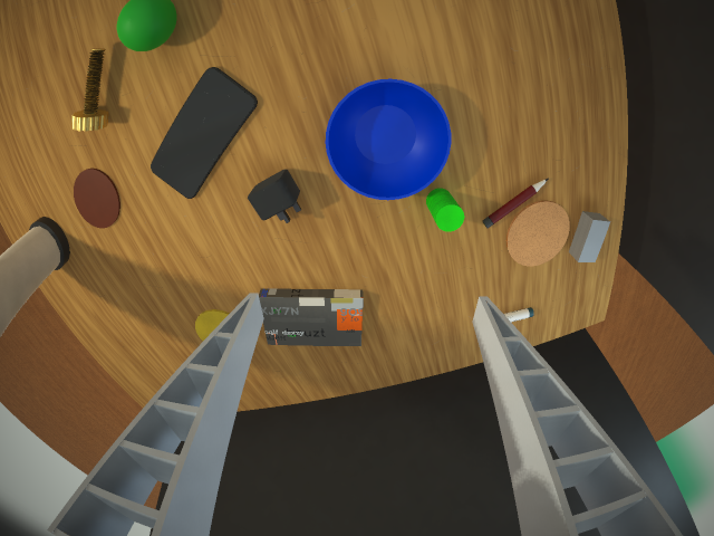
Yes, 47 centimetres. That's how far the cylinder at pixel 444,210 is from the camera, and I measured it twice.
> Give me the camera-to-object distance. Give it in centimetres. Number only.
47
